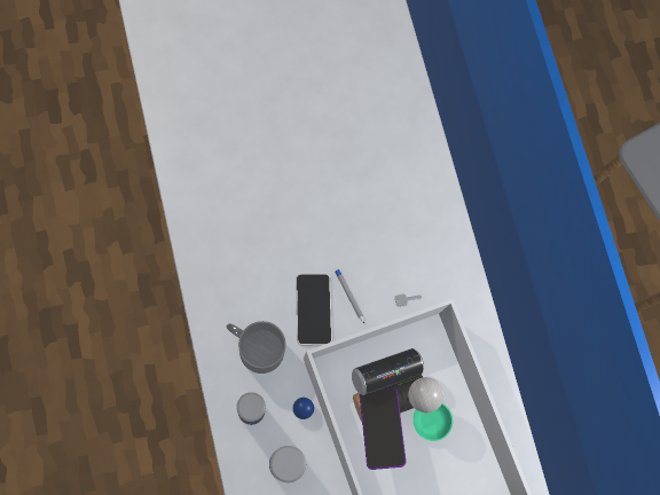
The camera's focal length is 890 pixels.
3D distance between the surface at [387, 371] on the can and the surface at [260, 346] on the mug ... 0.27 m
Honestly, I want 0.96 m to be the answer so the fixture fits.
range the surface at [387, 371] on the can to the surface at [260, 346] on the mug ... 0.27 m
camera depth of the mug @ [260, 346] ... 1.77 m
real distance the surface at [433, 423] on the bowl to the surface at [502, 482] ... 0.18 m
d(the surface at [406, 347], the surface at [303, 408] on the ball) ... 0.25 m
